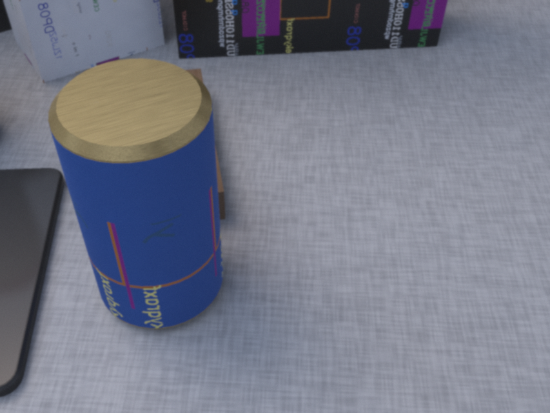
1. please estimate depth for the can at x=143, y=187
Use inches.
The can at x=143, y=187 sits about 9.9 in away.
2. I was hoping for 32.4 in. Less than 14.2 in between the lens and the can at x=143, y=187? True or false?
true
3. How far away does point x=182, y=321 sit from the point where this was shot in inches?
Close to 12.7 in.
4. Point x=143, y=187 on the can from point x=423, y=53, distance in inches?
I get 12.8 in.
